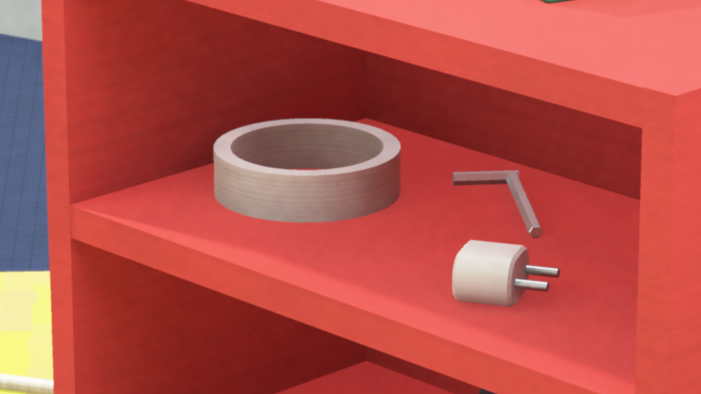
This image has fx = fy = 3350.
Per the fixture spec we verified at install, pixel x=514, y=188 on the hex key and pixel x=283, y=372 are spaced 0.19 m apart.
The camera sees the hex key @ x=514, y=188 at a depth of 1.58 m.
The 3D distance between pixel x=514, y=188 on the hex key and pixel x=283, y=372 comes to 0.19 m.
